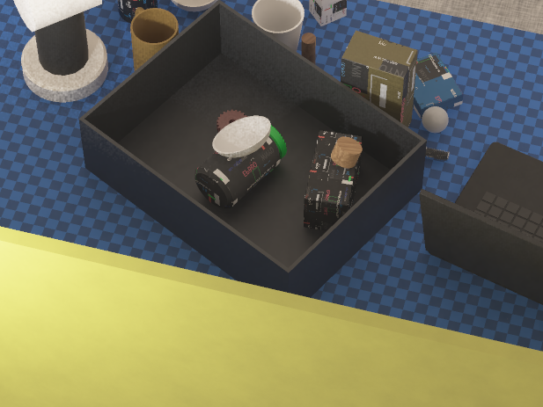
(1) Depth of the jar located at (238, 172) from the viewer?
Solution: 294 cm.
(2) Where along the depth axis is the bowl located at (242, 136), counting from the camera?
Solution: 296 cm.
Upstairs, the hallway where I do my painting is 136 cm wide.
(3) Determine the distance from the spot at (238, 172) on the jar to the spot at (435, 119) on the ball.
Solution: 32 cm.
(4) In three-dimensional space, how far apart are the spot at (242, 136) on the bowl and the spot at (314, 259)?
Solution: 24 cm.
